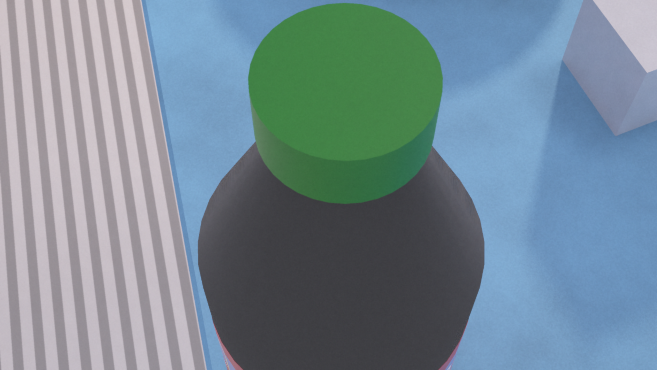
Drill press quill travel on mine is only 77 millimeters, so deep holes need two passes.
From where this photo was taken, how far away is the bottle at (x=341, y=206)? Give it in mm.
approximately 148 millimeters
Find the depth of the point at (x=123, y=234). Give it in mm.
approximately 1104 millimeters
